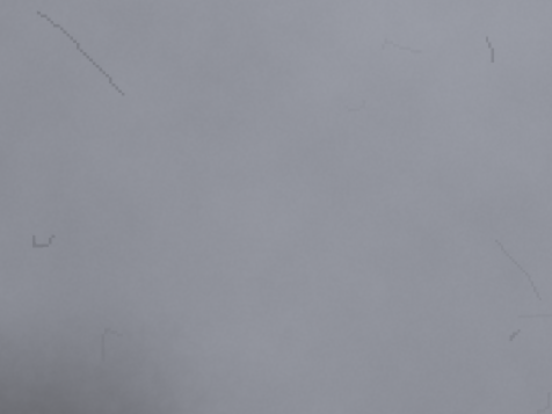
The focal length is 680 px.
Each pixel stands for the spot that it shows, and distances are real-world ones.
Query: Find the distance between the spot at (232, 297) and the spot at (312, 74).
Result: Roughly 54 millimeters in a straight line.
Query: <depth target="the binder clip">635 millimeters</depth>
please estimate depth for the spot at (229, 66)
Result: It's 154 millimeters away.
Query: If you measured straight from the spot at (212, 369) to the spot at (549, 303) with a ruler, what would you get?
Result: Estimated: 81 millimeters.
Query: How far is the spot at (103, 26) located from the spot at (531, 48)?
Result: Around 99 millimeters, point to point.
